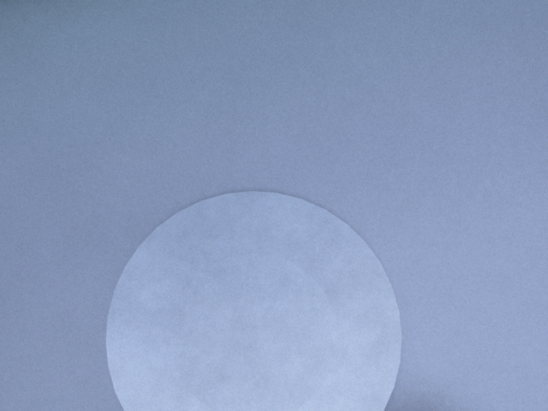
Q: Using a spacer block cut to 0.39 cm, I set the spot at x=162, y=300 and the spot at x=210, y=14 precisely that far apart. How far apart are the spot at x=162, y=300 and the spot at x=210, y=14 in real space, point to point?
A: That 0.39 cm doesn't fit this picture. I'd estimate 23.2 cm.
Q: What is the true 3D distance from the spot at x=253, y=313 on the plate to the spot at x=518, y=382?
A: About 21.8 cm.
